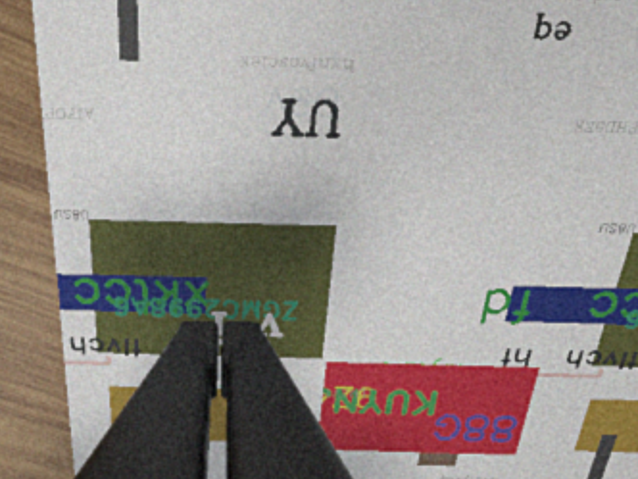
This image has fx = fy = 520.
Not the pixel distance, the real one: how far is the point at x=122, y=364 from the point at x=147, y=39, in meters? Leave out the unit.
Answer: 0.09
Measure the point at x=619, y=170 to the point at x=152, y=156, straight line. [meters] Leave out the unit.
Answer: 0.116
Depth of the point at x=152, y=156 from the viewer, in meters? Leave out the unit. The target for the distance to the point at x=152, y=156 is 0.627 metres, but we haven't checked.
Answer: 0.122
